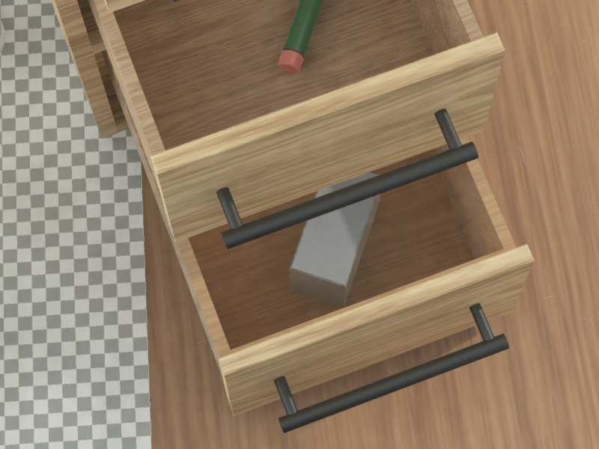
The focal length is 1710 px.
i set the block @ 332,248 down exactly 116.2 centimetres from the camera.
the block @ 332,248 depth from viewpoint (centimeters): 116.2
